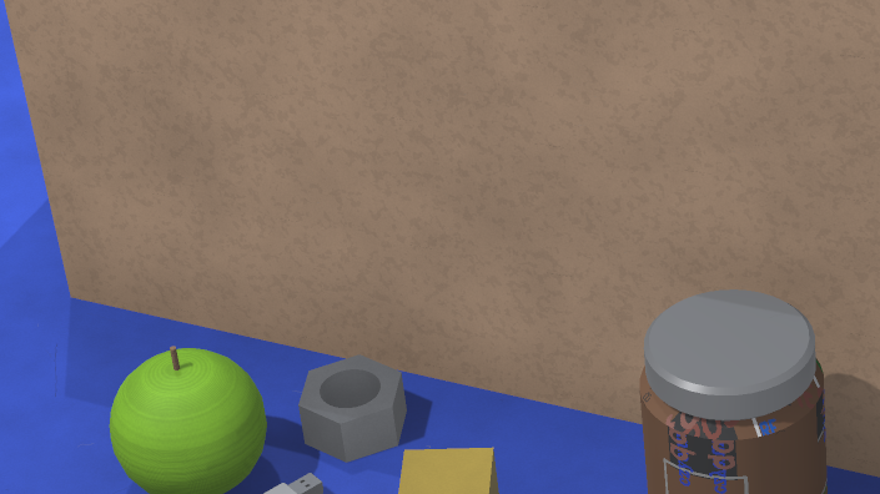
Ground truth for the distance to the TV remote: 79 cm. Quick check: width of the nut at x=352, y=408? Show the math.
Distance ≈ 110.3 cm
Endpoints: (301, 417), (405, 399)
Size in pixels = √((405 - 301)² + (417 - 399)²) = 106 px
Focal length ≈ 2750 px
Physical size = distance × size in pixels / focal length = 110.3 × 106 / 2750 = 4.3 cm
